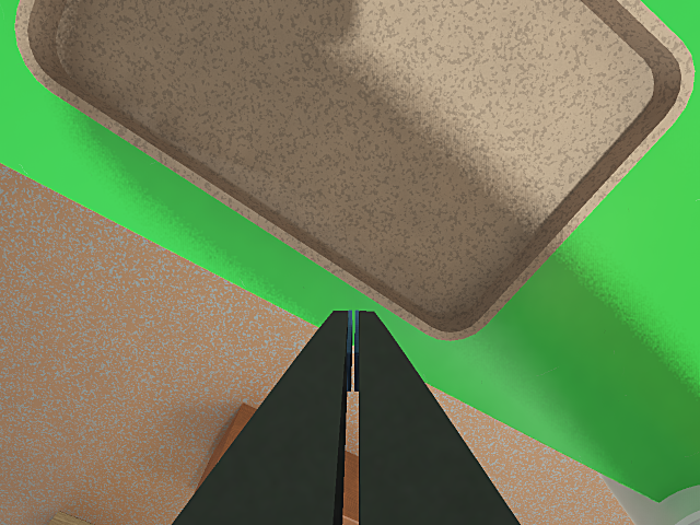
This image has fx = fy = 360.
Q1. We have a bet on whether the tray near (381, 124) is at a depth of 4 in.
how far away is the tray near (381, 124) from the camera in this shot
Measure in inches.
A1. 8

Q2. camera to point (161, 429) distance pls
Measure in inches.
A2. 56

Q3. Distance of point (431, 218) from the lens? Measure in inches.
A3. 9

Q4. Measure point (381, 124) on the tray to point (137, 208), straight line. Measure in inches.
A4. 6

